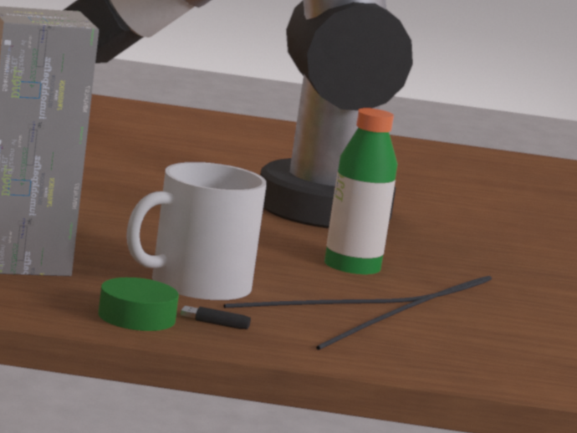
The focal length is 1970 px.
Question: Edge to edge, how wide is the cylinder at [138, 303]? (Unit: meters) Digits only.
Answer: 0.06

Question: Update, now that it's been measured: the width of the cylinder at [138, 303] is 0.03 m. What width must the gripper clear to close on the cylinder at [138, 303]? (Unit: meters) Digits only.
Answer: 0.03

